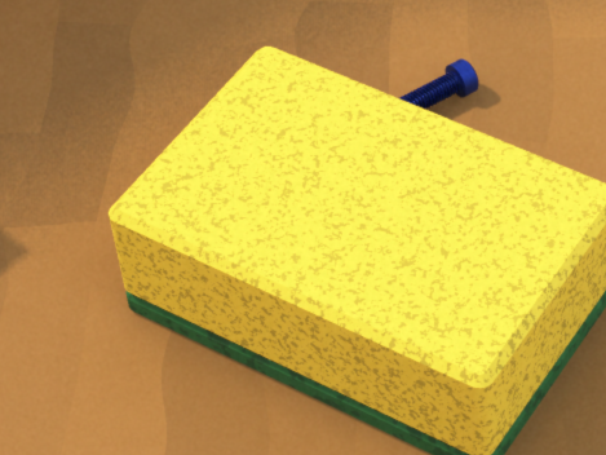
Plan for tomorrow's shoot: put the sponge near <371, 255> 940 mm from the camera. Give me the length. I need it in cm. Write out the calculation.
Depth ~ 46.9 cm
Endpoints: (165, 149), (578, 347)
Size in pixels = sqrt((578 - 165)**2 + (347 - 149)**2) = 458 px
Focal length ~ 2040 px
Real size = depth * size in pixels / focal length = 46.9 * 458 / 2040 = 10.5 cm
